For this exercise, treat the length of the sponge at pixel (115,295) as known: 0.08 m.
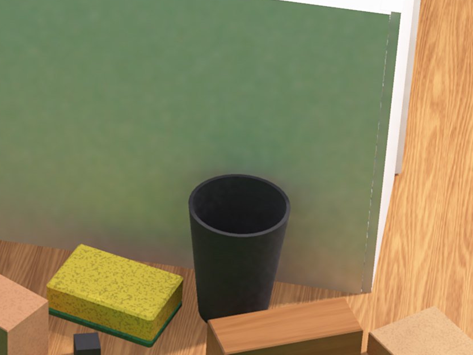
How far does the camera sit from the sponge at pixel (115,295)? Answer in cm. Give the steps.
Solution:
True span = 8.0 cm (given)
Edge pixels: (54, 275), (175, 315)
Apparent span = sqrt((175 - 54)^2 + (315 - 275)^2) = 127 px
Focal length ≈ 2410 px
Distance = focal length * true span / apparent span = 2410 * 8.0 / 127 = 151.8 cm
